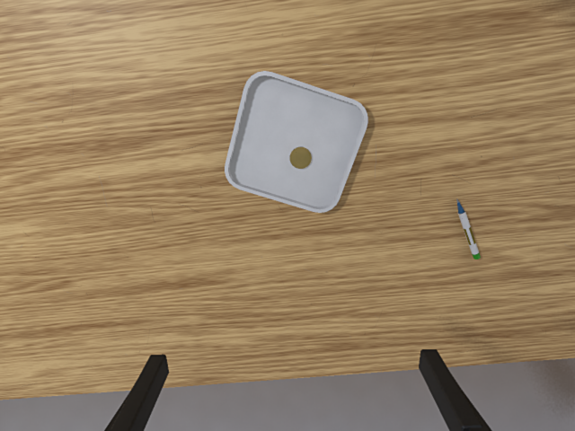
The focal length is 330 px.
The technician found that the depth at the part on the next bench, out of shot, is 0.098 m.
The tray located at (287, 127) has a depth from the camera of 0.361 m.
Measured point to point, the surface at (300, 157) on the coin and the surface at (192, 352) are 0.318 m apart.
